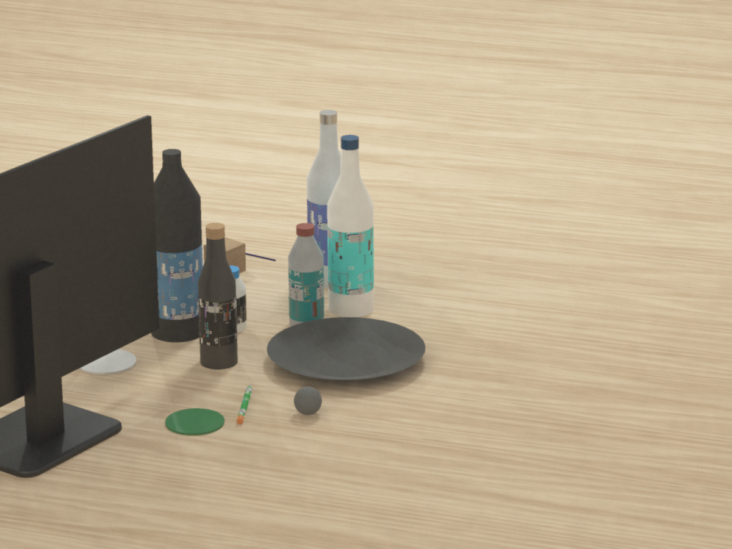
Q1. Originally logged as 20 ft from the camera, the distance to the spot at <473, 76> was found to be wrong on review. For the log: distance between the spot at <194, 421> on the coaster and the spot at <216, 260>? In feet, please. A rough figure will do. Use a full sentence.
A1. The segment joining the spot at <194, 421> on the coaster and the spot at <216, 260> has a length of 1 ft.

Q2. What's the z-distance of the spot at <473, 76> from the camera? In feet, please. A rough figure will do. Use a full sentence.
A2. Measured from the camera, the spot at <473, 76> is 18 ft away.

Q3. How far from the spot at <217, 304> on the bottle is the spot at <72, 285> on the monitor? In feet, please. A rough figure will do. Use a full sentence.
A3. A straight line from the spot at <72, 285> on the monitor to the spot at <217, 304> on the bottle would be 1 ft long.

